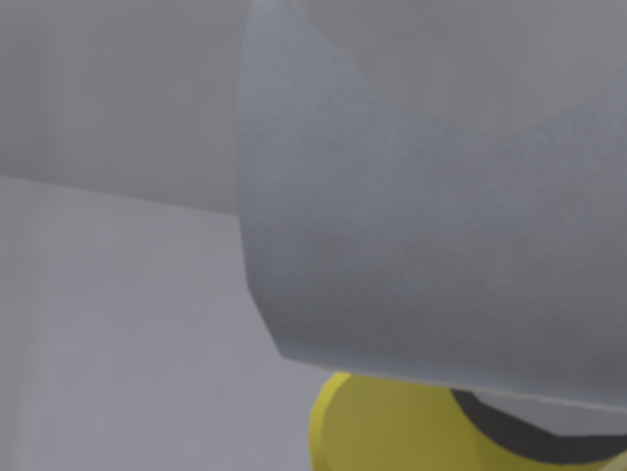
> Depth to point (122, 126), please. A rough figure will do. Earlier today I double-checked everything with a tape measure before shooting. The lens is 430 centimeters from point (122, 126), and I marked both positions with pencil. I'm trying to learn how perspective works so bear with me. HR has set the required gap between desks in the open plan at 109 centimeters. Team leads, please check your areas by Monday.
430 centimeters
